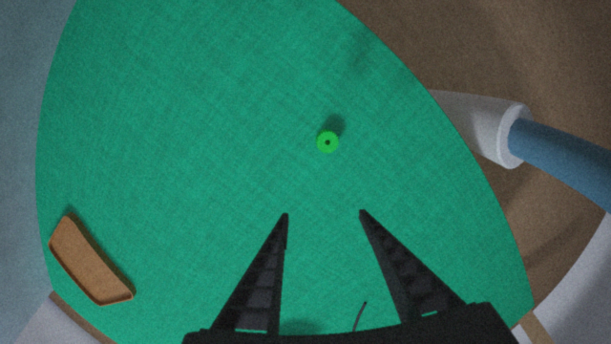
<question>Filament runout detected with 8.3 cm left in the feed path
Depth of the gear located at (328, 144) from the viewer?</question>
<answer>Estimated at 21.2 cm.</answer>
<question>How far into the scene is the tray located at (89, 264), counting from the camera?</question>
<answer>I'd estimate 29.7 cm.</answer>
